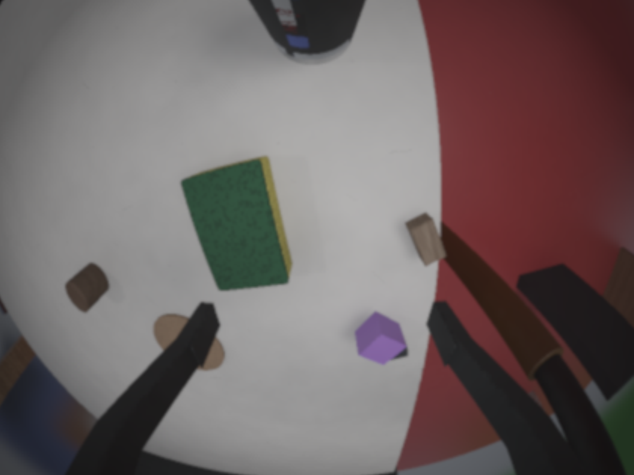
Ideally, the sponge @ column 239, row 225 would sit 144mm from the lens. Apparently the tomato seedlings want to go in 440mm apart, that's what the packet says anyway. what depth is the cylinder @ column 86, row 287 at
203mm
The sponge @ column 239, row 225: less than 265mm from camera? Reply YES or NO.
YES
